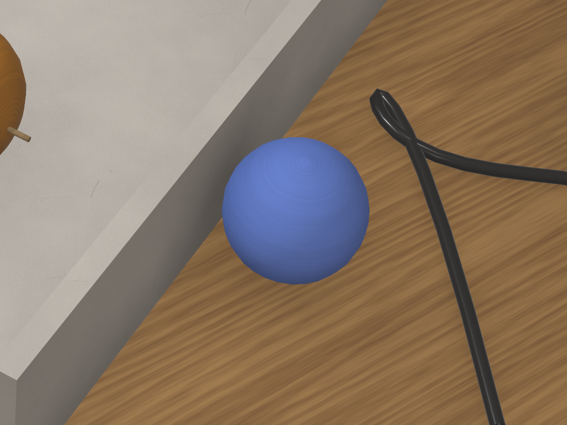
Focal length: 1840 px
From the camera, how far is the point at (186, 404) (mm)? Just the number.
731
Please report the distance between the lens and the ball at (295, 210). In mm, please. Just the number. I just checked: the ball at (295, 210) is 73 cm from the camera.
730
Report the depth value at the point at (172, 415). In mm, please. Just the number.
724
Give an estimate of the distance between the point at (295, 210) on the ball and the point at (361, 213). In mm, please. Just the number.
31
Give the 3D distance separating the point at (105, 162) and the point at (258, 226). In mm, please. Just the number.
98
